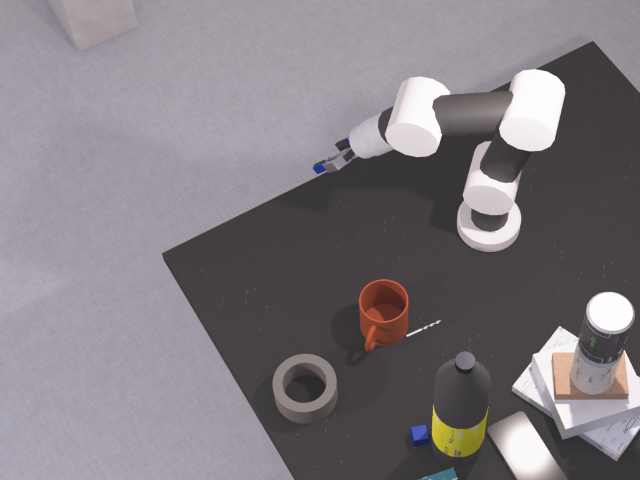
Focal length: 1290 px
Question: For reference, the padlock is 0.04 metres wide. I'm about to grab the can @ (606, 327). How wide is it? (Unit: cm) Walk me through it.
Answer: Distance ≈ 197.4 cm
Opposite edges: (583, 320), (628, 335)
Apparent size = √((628 - 583)² + (335 - 320)²) = 47 px
True size = distance · apparent size / focal length = 197.4 · 47 / 1290 = 7.2 cm
